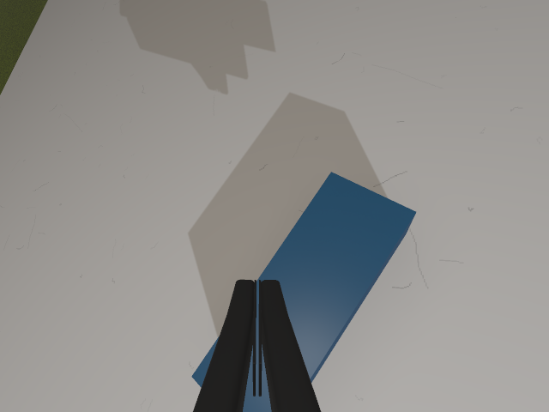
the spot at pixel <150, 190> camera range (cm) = 26.7
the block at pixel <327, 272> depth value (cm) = 15.5
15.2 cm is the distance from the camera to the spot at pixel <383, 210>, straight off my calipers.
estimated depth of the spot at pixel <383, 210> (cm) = 15.2
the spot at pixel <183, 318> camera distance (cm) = 20.5
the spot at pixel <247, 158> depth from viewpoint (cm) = 23.9
